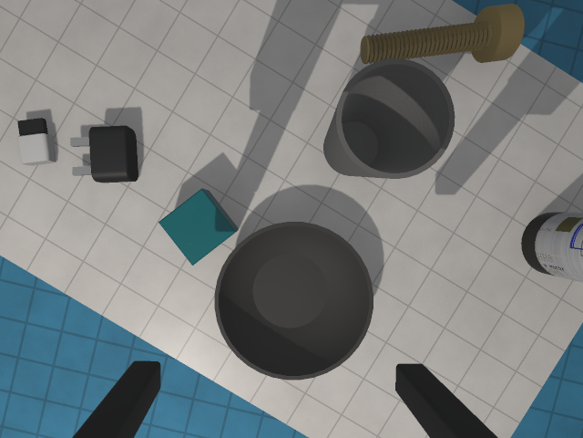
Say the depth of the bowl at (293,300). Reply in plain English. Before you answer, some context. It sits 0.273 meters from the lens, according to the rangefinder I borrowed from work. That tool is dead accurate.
The camera is separated from the bowl at (293,300) by 0.273 meters.

